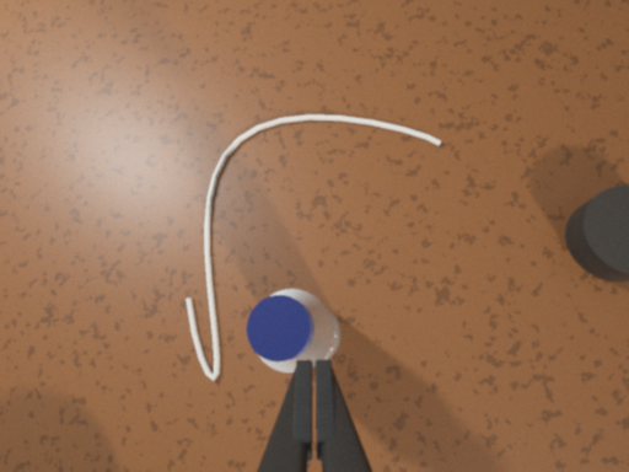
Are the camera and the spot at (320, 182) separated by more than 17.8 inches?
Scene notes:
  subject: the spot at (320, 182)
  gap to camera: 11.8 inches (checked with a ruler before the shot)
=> no
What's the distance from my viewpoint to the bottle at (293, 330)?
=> 7 inches
